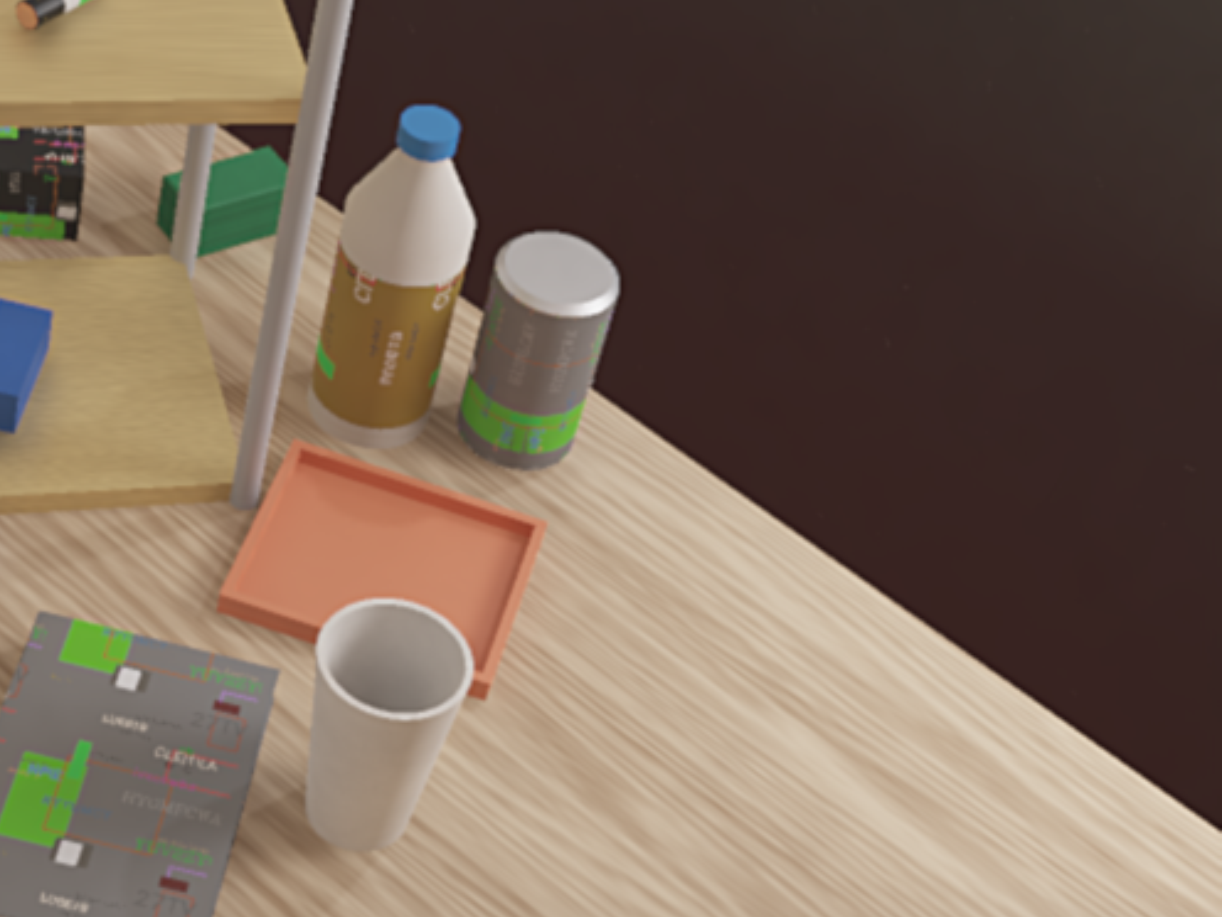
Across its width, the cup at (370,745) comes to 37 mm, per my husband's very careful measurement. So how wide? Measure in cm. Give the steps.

Real span ~ 3.7 cm (from the question)
No estimate is needed, so the answer is 3.7 cm.
